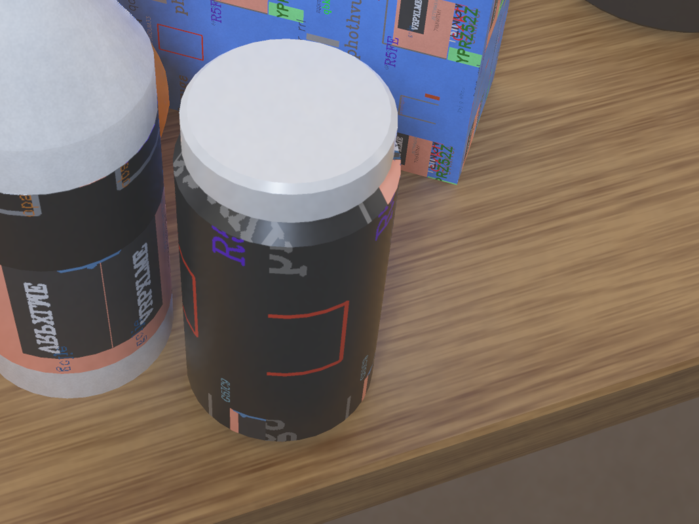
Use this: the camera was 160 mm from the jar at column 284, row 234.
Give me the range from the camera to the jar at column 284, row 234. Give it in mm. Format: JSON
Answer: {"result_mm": 160}
